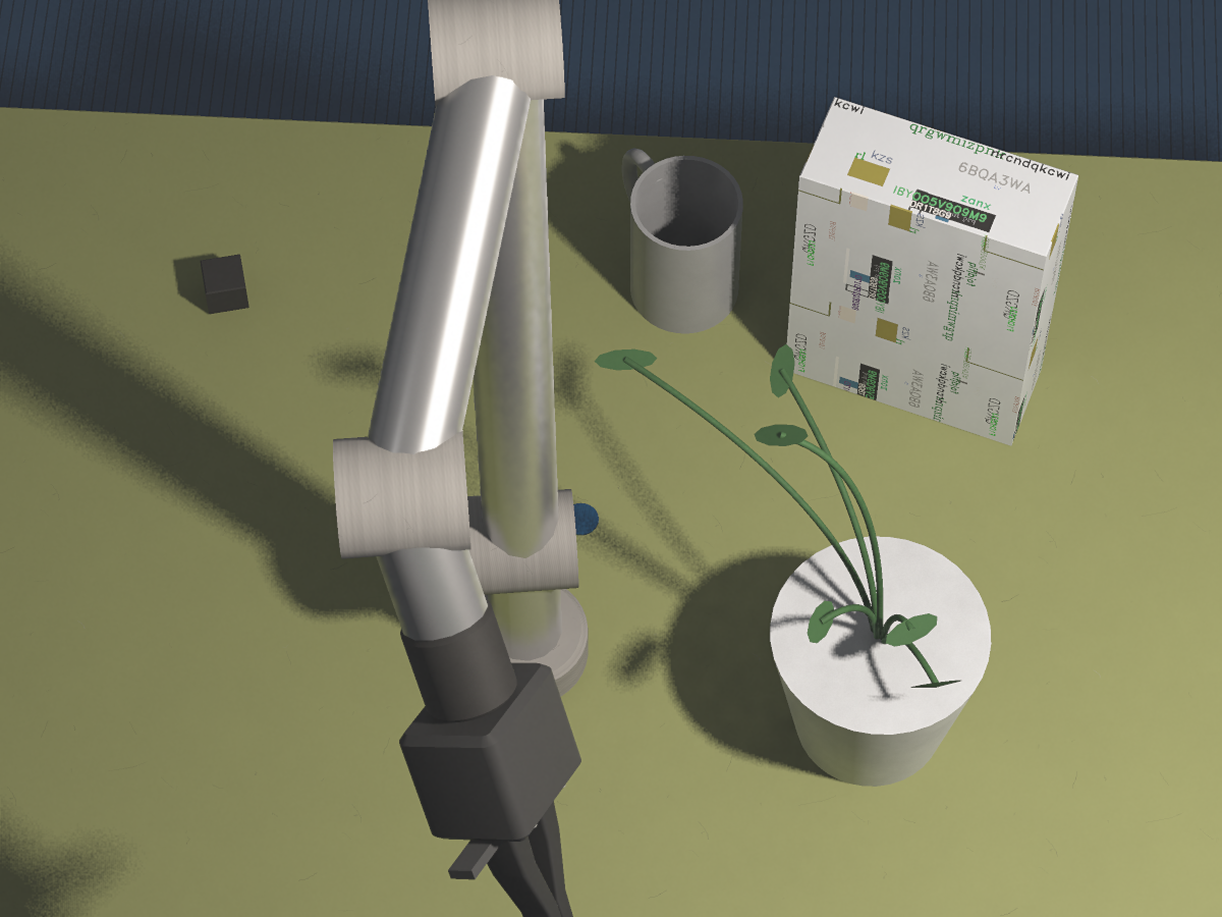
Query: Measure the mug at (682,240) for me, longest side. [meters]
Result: 0.12 meters
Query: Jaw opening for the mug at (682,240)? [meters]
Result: 0.07 meters
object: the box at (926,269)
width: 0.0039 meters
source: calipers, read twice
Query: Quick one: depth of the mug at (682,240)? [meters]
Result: 2.49 meters
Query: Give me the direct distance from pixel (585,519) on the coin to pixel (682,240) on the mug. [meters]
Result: 0.21 meters
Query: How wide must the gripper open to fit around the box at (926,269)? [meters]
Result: About 0.17 meters, going by the photo. Is 0.0039 meters a typo?
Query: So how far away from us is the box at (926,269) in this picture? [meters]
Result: 2.28 meters
